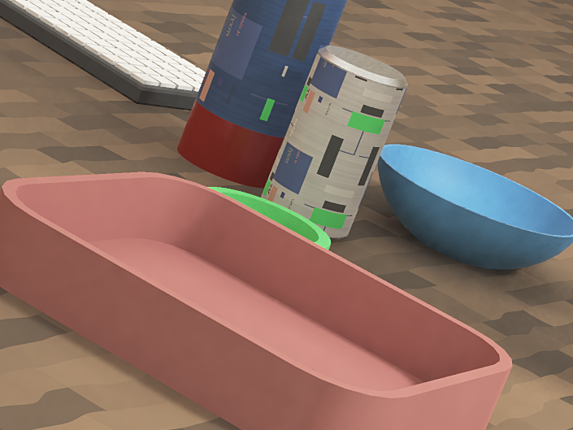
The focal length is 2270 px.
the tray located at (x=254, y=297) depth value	1.36 metres
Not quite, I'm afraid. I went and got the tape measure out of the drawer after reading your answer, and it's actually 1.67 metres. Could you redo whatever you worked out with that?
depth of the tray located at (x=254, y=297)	1.67 metres
